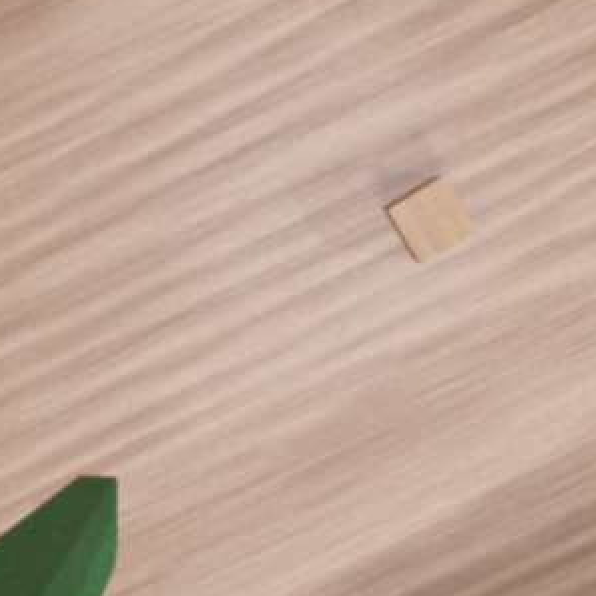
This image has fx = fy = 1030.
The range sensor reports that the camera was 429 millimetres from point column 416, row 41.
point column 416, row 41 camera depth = 429 millimetres.
